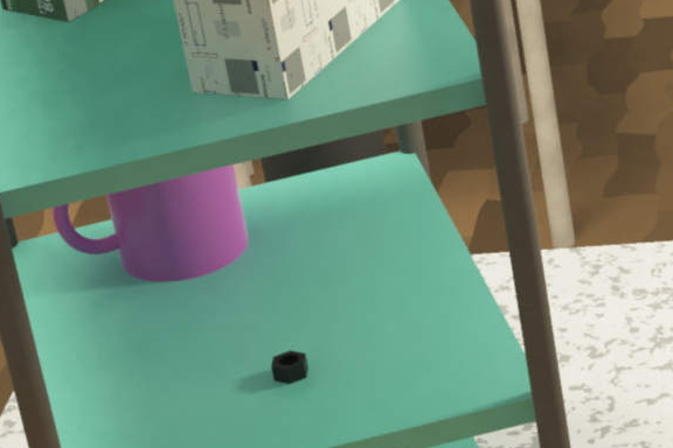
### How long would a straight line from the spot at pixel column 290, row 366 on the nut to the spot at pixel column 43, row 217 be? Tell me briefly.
Roughly 226 cm in a straight line.

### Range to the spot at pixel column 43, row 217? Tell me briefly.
390 cm.

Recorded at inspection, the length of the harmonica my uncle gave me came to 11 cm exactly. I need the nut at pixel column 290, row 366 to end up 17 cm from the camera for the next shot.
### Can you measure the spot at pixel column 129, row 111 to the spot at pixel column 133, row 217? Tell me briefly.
Estimated: 24 cm.

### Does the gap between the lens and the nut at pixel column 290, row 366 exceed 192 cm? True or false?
false

